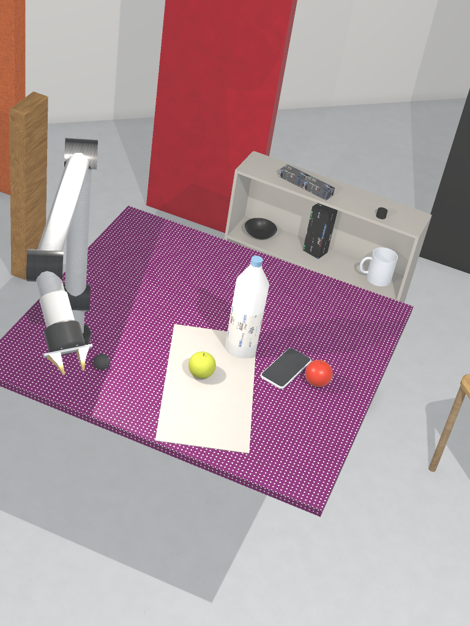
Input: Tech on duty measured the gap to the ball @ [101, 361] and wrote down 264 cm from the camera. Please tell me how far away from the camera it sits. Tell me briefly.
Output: The camera is 264 cm from the ball @ [101, 361].
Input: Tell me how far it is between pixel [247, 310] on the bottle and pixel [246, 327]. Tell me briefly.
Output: It comes to 6 cm.
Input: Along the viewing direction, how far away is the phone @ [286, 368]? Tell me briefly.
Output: The camera is 276 cm from the phone @ [286, 368].
